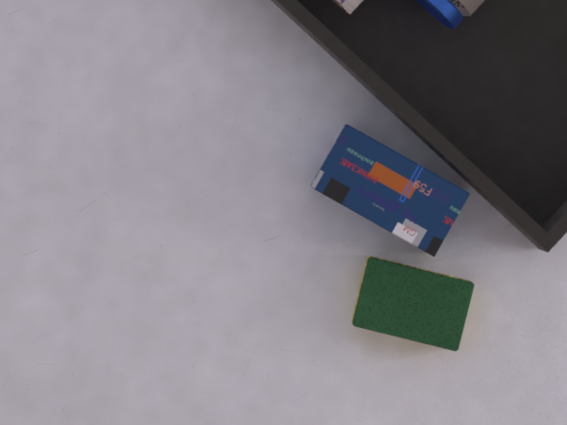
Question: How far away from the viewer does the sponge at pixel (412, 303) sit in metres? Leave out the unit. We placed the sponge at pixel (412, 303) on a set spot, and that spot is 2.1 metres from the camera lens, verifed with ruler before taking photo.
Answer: 2.1

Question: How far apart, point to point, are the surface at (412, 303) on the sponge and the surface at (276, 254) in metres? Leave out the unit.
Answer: 0.13

